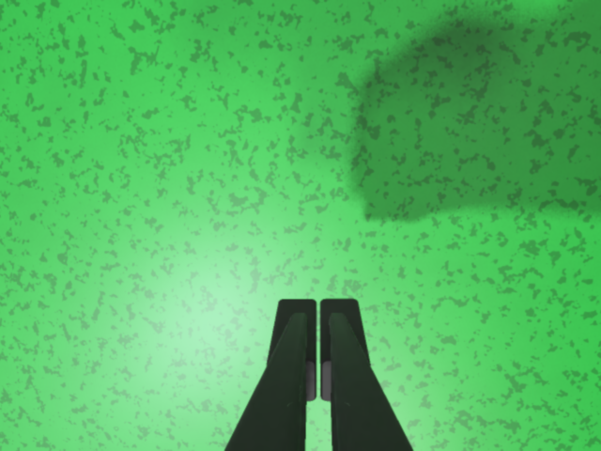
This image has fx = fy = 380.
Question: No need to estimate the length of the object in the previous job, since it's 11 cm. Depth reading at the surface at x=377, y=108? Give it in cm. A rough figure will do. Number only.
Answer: 15

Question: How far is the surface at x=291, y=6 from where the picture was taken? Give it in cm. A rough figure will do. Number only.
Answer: 15

